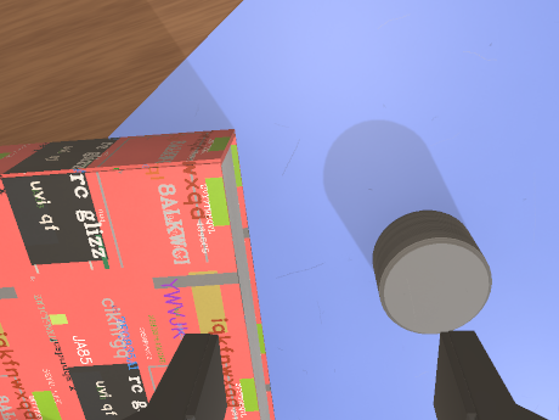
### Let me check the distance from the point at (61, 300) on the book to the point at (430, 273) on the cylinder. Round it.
12 cm

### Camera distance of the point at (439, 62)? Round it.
17 cm

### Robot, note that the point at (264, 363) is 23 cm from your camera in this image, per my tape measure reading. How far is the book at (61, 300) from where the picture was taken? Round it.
18 cm

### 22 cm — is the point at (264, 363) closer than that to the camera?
No

